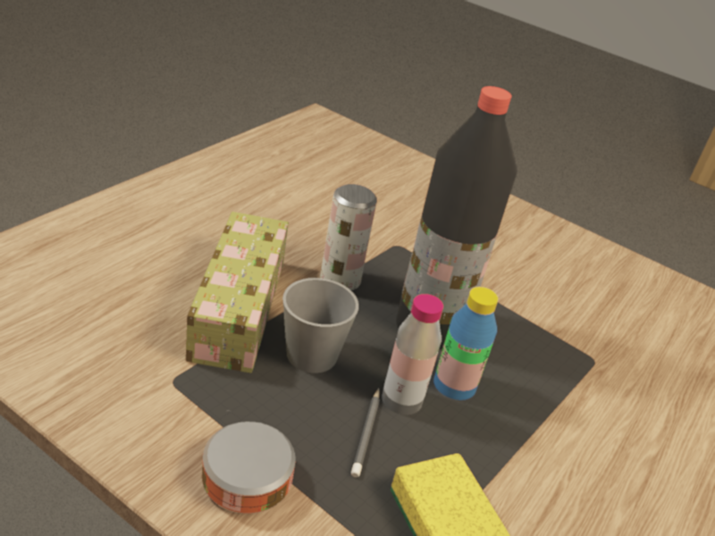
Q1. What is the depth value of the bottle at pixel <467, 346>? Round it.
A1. 81 cm

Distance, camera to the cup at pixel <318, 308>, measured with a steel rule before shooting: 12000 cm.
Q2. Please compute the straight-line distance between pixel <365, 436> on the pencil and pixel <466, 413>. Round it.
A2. 13 cm

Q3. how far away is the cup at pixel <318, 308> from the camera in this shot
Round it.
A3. It looks closer to 88 cm, so I'd double-check that 12000 cm.

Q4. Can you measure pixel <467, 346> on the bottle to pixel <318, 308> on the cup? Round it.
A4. 18 cm

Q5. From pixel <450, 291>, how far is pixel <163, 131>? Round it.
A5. 254 cm

